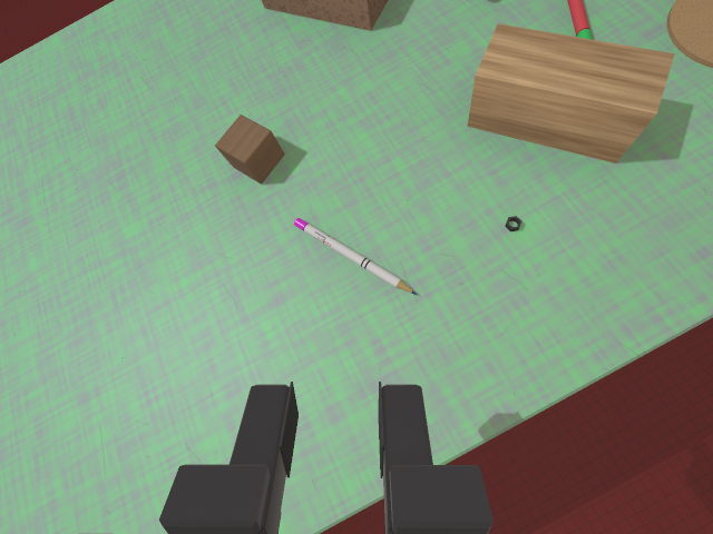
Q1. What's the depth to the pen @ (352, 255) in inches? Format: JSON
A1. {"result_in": 11.4}

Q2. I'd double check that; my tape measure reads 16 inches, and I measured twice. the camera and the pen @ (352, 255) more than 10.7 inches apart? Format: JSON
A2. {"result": true}

